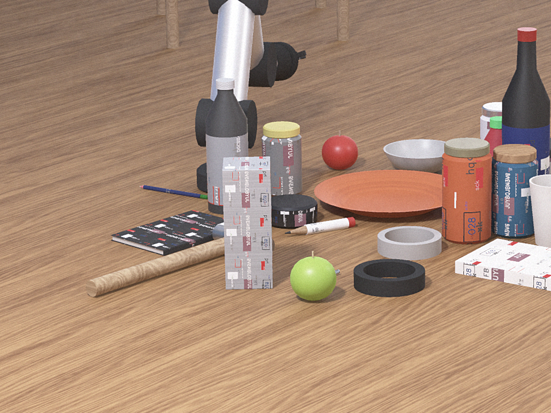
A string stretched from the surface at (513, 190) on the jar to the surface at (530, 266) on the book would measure 0.2 m.
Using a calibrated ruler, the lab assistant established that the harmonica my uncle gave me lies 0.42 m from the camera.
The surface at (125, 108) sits 4.11 m from the camera.
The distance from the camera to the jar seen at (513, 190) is 3.22 m.
